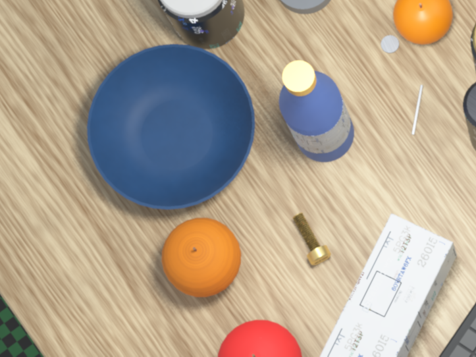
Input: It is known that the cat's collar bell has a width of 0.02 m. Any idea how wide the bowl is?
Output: 0.17 m
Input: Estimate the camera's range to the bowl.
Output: 2.66 m
